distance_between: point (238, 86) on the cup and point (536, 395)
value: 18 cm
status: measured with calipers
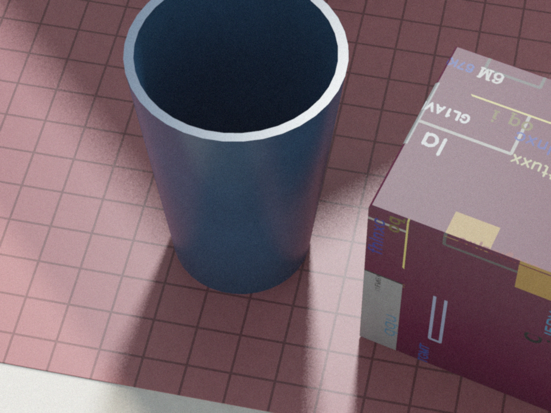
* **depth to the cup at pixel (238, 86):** 74 cm
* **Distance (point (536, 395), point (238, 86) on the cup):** 18 cm
